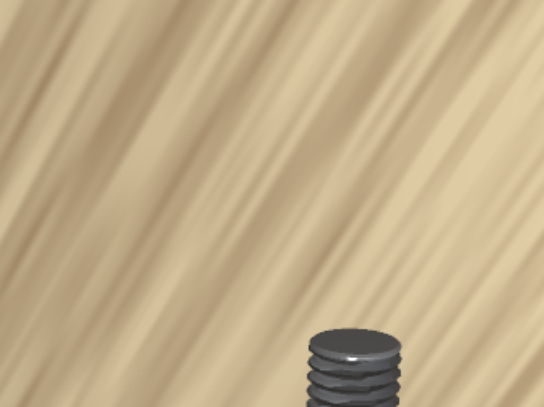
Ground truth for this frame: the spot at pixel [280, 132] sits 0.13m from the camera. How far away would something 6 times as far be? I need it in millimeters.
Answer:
780 mm.
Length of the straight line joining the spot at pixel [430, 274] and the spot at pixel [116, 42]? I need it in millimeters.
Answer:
64 mm.
